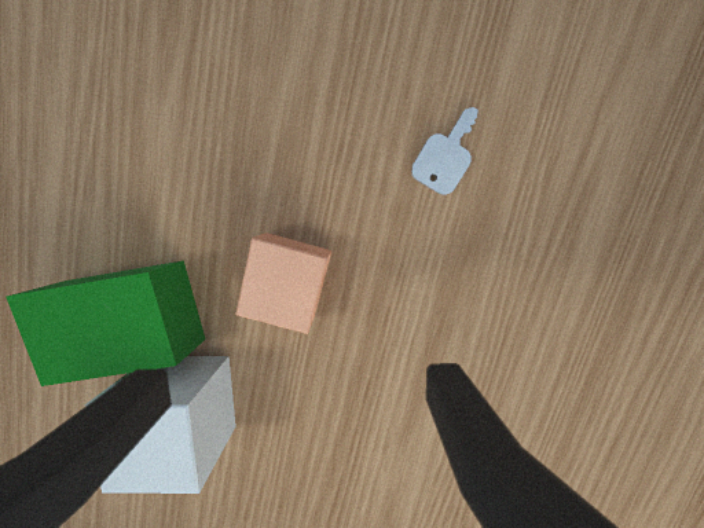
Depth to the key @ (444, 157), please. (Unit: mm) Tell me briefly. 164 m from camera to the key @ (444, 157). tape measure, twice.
About 164 millimeters, going by the photo. Is 164 m a typo?
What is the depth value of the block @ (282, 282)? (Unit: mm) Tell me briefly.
About 155 millimeters from the camera.
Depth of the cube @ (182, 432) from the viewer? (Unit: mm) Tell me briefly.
It's roughly 146 millimeters from the lens.
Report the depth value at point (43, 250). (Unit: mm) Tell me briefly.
Maybe 181 millimeters.
